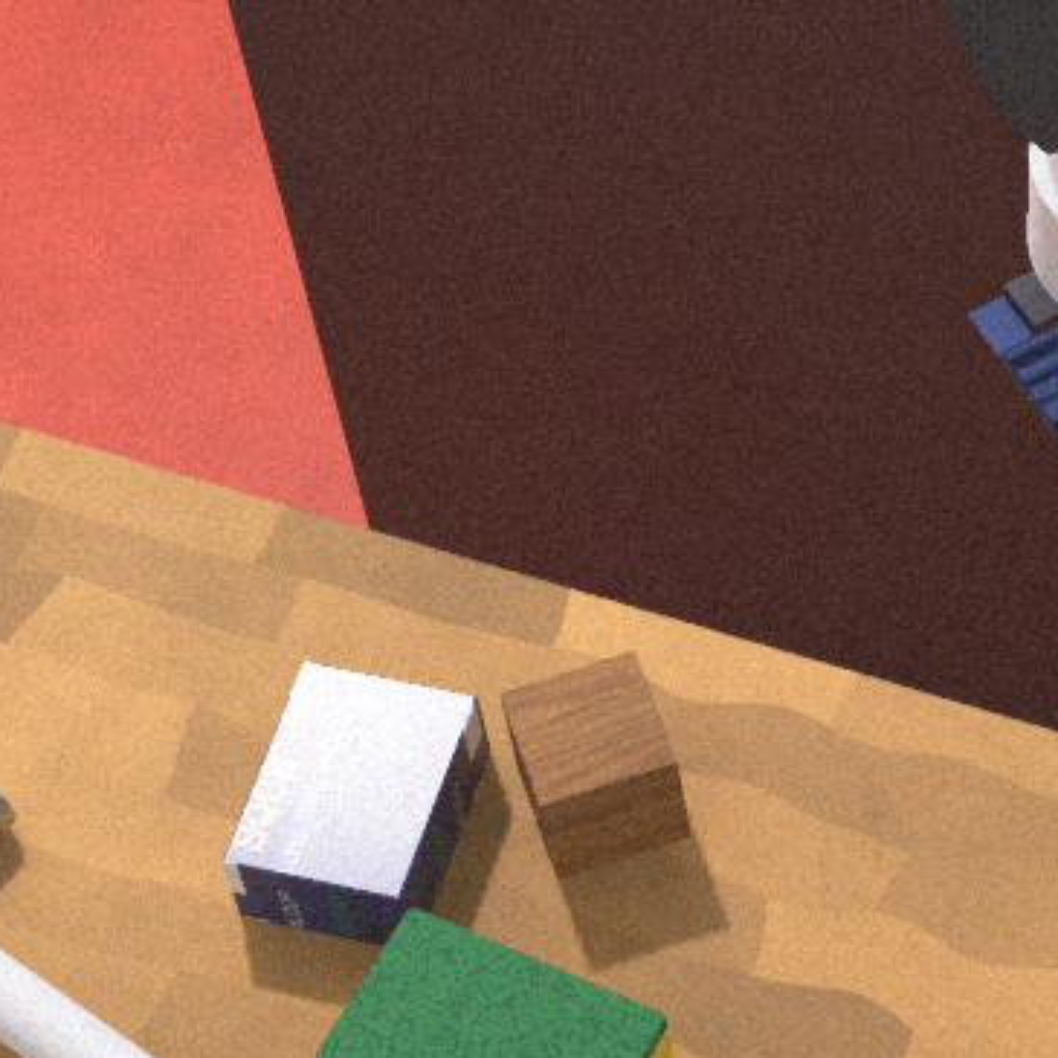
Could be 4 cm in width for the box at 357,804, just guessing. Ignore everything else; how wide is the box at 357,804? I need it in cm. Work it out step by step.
Distance from the camera ≈ 147.1 cm
Edges: (263, 769), (455, 842)
Apparent size = √((455 - 263)² + (842 - 769)²) = 205 px
Focal length ≈ 4340 px
Physical size = distance from the camera × apparent size / focal length = 147.1 × 205 / 4340 = 6.9 cm
